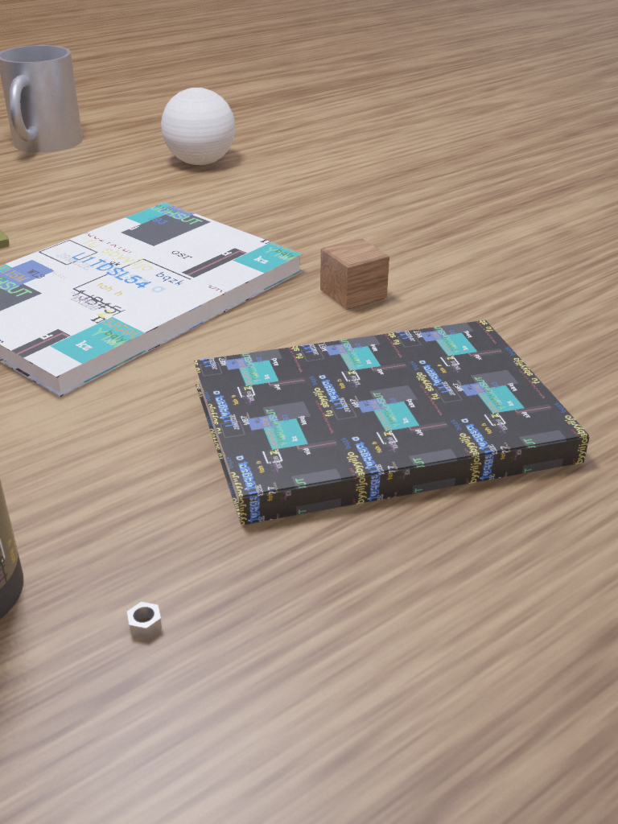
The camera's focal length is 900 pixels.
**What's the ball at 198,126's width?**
2.5 in.

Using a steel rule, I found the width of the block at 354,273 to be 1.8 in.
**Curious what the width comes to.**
1.8 in.

